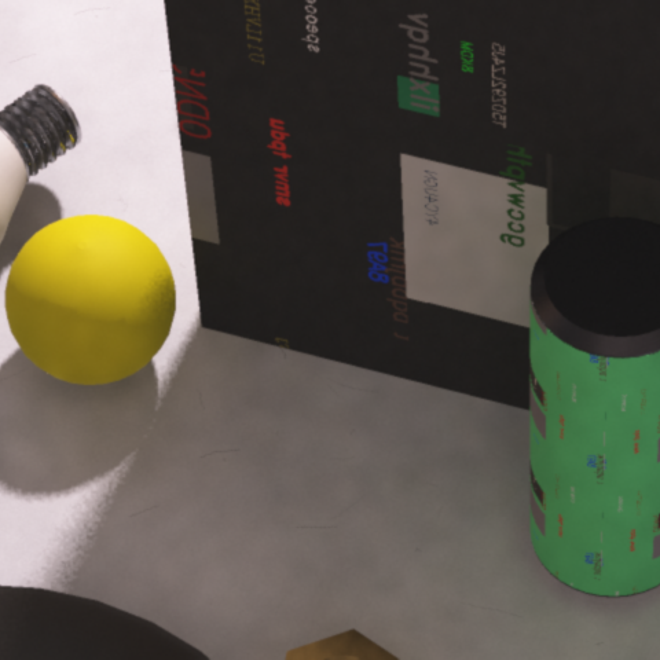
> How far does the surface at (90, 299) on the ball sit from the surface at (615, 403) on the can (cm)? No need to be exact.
~20 centimetres
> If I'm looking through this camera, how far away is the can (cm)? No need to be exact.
~106 centimetres
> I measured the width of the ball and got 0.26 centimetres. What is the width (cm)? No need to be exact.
Roughly 6 centimetres. The 0.26 centimetres figure must have the wrong number or unit.
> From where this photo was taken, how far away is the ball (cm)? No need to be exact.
~116 centimetres
